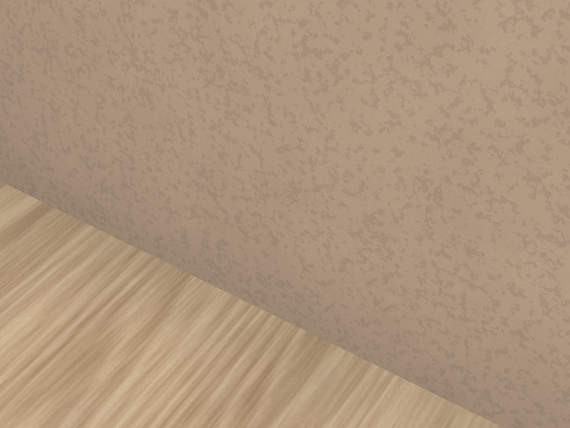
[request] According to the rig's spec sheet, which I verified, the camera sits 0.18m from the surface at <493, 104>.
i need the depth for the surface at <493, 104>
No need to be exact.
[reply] 0.18m.
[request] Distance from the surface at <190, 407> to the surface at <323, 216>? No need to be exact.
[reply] 0.06m.
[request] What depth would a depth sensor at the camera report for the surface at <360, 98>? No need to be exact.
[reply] 0.2m.
